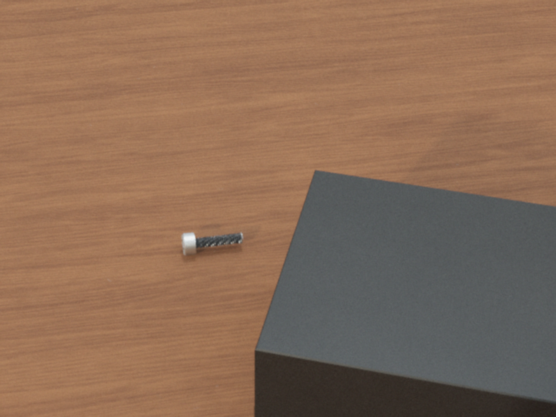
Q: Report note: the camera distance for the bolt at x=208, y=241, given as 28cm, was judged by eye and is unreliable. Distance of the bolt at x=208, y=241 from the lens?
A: 81.2cm
